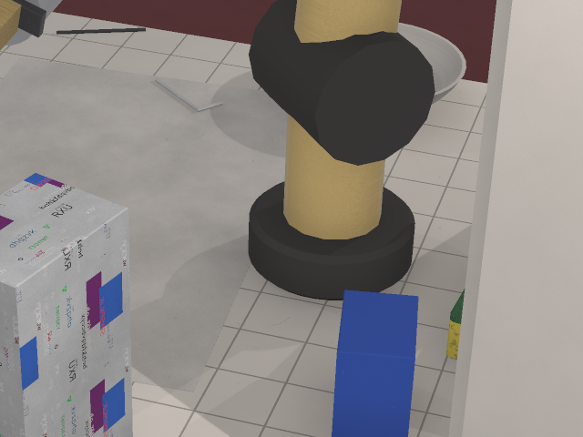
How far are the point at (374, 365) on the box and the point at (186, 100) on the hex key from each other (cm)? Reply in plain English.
approx 43.8 cm

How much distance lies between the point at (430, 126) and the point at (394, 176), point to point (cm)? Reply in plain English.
Straight line: 8.5 cm.

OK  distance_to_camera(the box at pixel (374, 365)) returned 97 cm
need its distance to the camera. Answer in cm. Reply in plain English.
The camera is 97 cm from the box at pixel (374, 365).

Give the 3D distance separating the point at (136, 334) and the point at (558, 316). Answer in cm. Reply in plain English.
Straight line: 38.1 cm.

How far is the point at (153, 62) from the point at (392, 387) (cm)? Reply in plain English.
It comes to 53.6 cm.

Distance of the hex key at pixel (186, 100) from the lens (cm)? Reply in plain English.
That's 136.2 cm.

